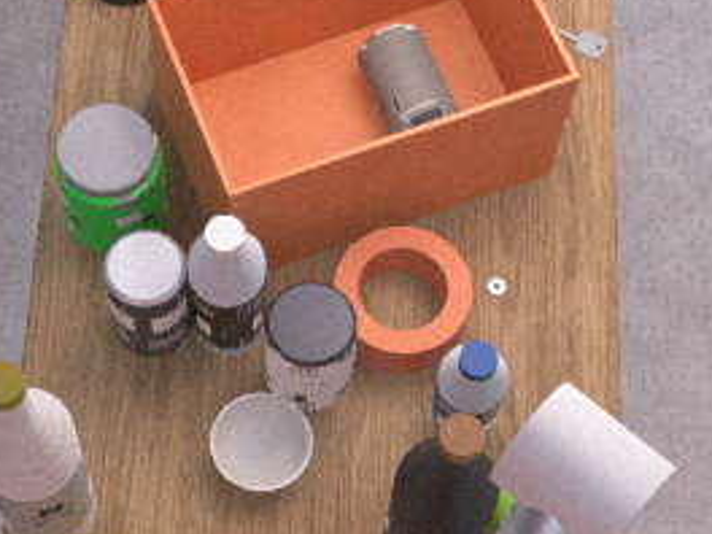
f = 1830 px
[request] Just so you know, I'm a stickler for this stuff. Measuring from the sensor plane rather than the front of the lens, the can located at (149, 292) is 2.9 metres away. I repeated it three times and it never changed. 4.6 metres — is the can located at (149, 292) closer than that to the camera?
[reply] yep
